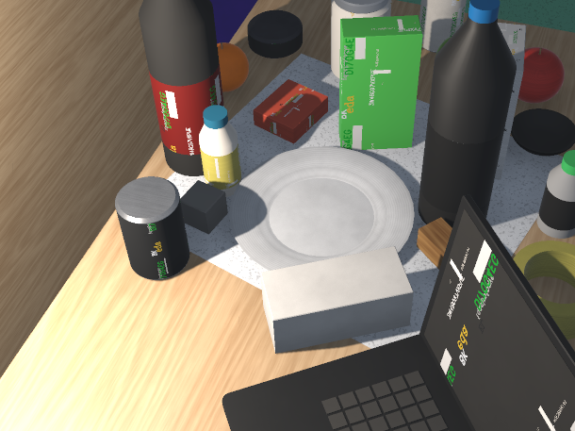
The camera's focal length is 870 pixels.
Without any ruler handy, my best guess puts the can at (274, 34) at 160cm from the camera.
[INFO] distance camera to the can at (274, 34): 132.6cm
